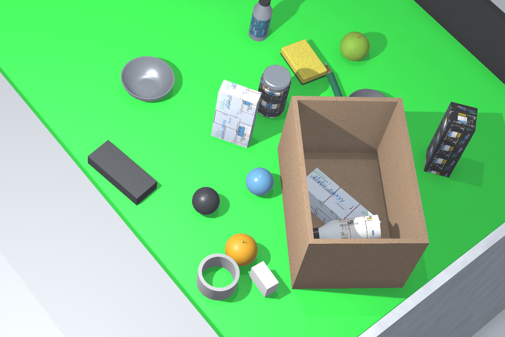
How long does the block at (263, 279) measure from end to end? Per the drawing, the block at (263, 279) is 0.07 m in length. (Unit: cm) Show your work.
Real size ~ 7.0 cm (your figure)
There's nothing to calculate: the length is 7.0 cm.
